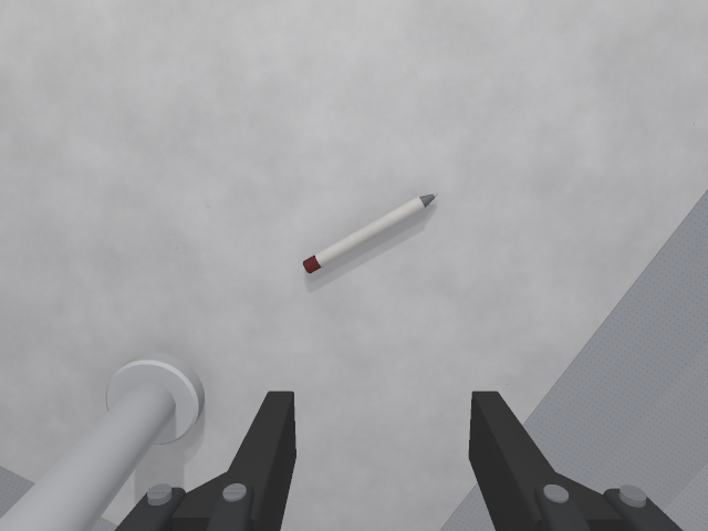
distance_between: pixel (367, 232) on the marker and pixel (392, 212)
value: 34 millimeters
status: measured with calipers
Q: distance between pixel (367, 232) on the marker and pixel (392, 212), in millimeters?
34 millimeters
